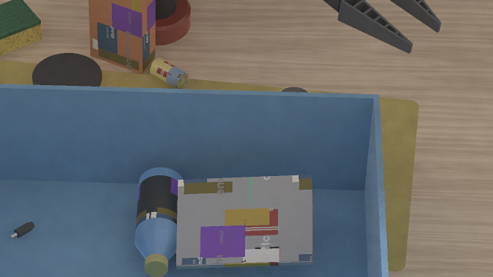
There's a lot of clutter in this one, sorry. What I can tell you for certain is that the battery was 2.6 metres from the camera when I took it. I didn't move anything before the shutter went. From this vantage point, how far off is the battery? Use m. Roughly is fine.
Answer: 2.6 metres.
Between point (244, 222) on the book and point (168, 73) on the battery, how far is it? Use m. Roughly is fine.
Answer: 0.3 metres.
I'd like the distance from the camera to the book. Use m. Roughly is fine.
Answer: 2.3 metres.
